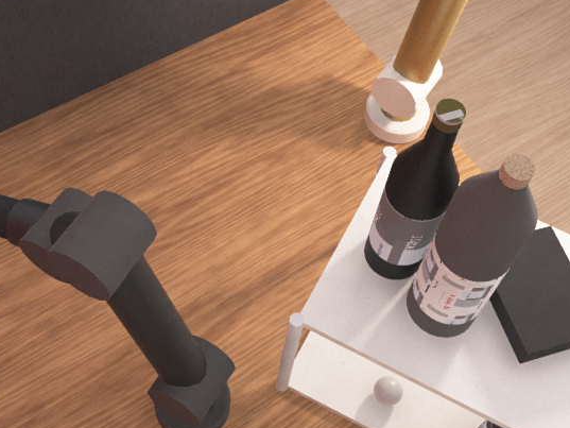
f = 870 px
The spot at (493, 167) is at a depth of 222.6 centimeters.
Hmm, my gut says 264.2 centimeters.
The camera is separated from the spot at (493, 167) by 222.6 centimeters.
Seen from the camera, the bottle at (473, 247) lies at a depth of 86.9 centimeters.
